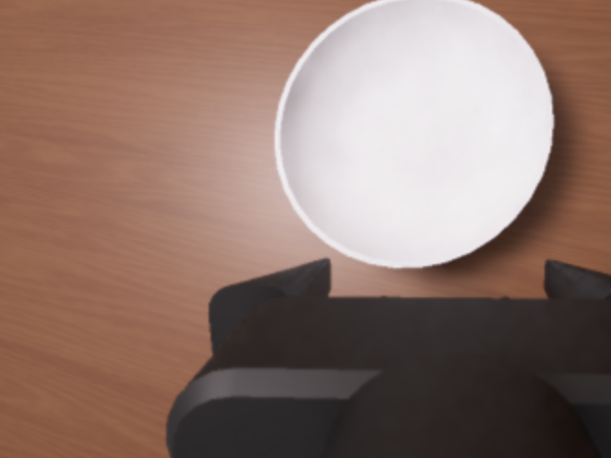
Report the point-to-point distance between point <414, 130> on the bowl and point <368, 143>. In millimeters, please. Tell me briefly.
Around 30mm.
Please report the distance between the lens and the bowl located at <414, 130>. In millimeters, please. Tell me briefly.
Depth: 240mm.
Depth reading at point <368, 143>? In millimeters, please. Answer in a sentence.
The depth is 253mm.
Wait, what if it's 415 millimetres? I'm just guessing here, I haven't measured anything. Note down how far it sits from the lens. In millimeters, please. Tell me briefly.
253mm, roughly.
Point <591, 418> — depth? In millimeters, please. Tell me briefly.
Roughly 69mm.
